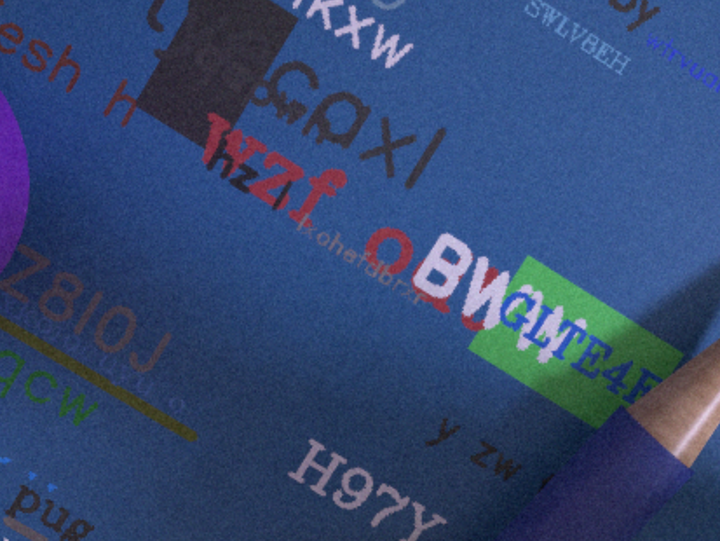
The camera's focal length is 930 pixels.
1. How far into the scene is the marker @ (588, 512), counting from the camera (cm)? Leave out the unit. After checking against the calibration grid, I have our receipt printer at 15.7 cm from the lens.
16.3
